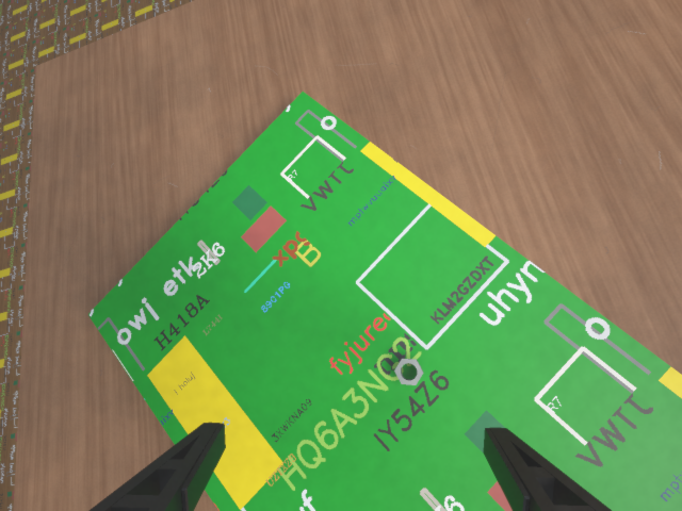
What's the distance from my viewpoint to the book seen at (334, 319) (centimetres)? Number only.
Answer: 16.2
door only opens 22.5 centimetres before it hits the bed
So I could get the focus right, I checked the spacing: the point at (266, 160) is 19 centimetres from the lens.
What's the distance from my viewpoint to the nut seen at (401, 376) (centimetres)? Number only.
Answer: 14.5
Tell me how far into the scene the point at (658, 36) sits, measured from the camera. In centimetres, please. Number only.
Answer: 16.9
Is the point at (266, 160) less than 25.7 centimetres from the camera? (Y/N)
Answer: Y.
